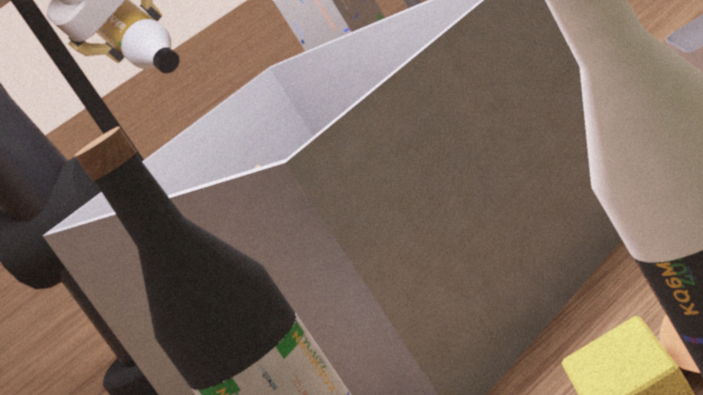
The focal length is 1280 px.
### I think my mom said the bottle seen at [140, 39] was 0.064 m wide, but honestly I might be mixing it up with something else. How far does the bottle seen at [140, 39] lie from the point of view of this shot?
approx. 1.565 m

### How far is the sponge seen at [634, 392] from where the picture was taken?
approx. 0.704 m

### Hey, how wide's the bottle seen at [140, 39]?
approx. 0.059 m

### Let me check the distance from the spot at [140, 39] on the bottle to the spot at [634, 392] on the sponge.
approx. 1.027 m

